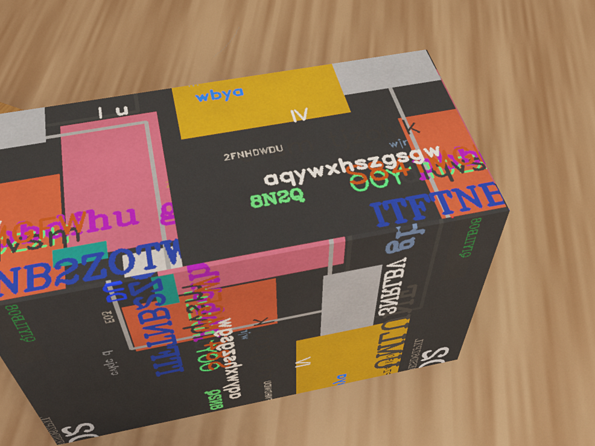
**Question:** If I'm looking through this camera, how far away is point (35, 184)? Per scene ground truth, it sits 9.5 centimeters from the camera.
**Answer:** 9.5 centimeters

